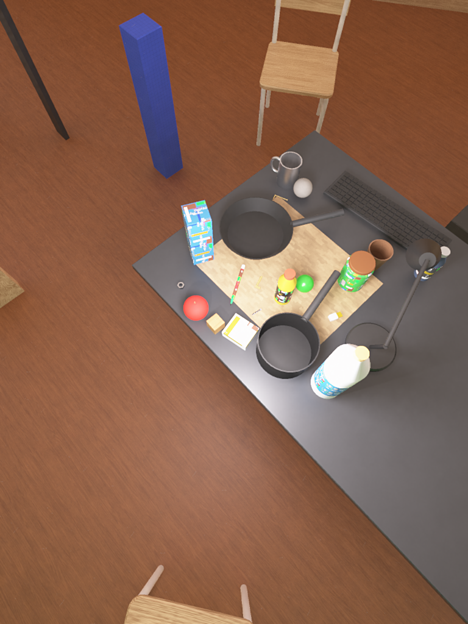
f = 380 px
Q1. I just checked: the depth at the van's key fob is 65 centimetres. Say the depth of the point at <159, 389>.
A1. around 200.2 centimetres

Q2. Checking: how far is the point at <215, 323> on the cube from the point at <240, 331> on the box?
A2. around 7.6 centimetres

